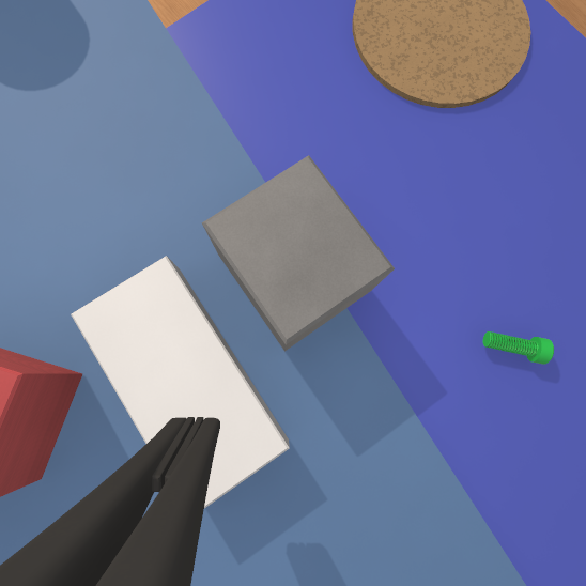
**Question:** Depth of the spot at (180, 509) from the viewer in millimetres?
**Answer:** 80 mm from the camera.

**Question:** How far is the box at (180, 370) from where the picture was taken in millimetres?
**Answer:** Around 175 mm.

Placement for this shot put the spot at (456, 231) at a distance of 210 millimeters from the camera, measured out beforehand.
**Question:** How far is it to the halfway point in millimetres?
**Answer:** It works out to 105 mm.

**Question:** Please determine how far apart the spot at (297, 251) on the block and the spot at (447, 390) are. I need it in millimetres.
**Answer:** It comes to 101 mm.

